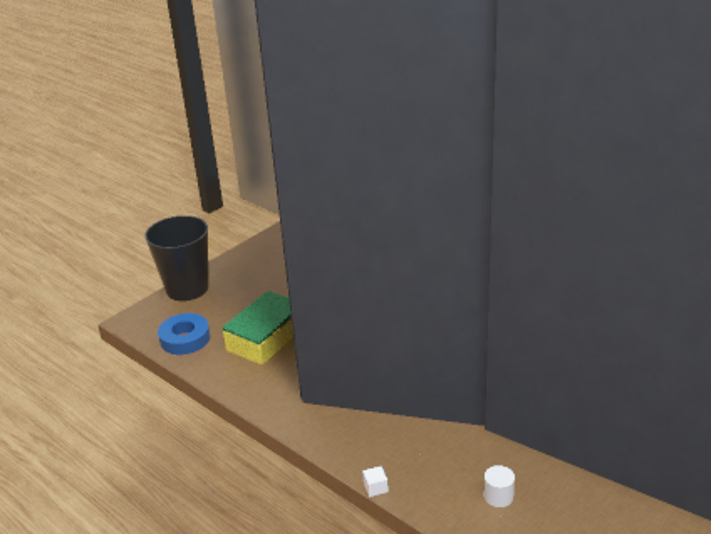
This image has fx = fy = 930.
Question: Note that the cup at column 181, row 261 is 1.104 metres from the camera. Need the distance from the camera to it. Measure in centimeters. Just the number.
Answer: 110.4

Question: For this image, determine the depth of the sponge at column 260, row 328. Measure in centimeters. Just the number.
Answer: 103.2

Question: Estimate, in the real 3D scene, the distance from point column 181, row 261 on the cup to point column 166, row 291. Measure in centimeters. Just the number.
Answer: 6.3

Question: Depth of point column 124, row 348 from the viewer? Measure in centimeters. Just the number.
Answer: 109.1

